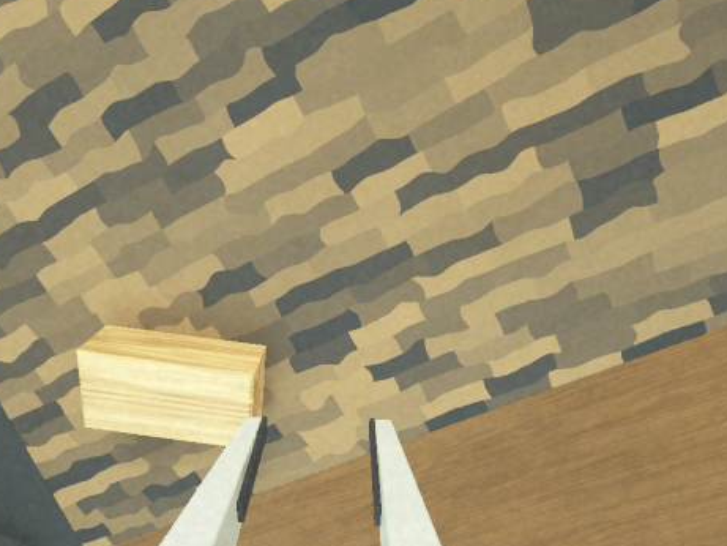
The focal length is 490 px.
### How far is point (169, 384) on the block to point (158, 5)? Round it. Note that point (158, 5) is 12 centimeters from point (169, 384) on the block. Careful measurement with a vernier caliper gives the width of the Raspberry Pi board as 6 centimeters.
12 centimeters

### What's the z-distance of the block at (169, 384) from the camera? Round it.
Approximately 16 centimeters

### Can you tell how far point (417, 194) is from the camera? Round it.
Approximately 17 centimeters

